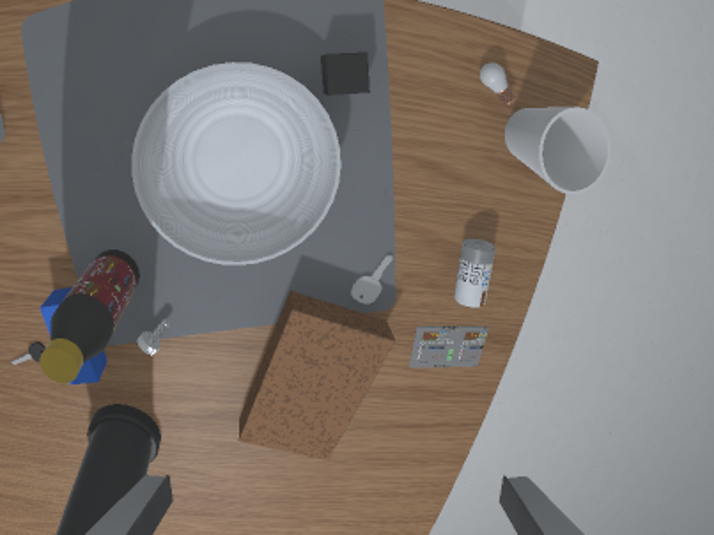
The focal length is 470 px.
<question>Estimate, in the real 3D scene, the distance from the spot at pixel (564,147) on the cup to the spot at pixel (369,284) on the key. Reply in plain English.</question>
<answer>The spot at pixel (564,147) on the cup and the spot at pixel (369,284) on the key are 0.234 m apart.</answer>
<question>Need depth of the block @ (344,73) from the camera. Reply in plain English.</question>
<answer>Seen from the camera, the block @ (344,73) lies at a depth of 0.354 m.</answer>
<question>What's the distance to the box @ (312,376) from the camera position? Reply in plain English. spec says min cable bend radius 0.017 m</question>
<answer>The camera sees the box @ (312,376) at a depth of 0.454 m.</answer>
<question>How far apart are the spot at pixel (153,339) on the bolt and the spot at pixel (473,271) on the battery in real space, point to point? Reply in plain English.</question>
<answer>Going straight from the spot at pixel (153,339) on the bolt to the spot at pixel (473,271) on the battery covers 0.321 m.</answer>
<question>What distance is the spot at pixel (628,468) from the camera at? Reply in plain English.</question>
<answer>The range from the camera to the spot at pixel (628,468) is 2.056 m.</answer>
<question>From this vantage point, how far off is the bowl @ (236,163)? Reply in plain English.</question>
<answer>The bowl @ (236,163) is at a depth of 0.396 m.</answer>
